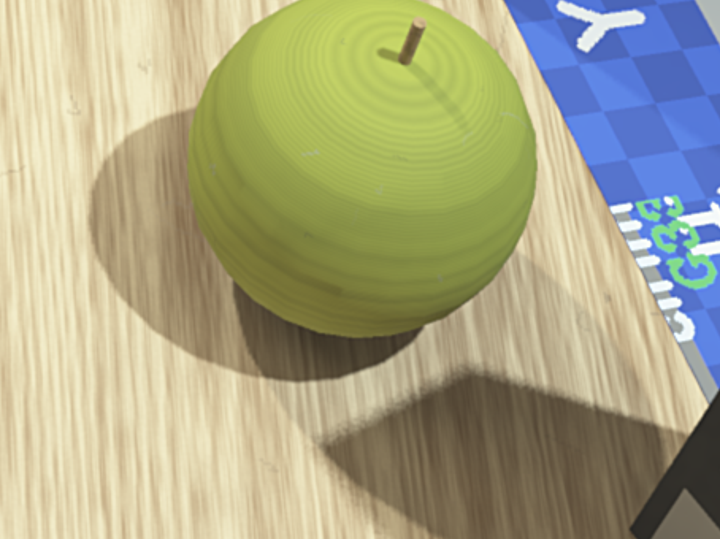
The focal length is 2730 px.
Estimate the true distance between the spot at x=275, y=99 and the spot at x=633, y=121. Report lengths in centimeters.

11.4 centimeters.

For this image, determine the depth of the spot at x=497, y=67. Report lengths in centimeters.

48.8 centimeters.

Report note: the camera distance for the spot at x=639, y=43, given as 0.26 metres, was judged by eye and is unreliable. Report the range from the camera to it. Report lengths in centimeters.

57.6 centimeters.

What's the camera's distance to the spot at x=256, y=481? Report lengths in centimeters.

48.8 centimeters.

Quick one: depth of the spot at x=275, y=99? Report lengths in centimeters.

47.3 centimeters.

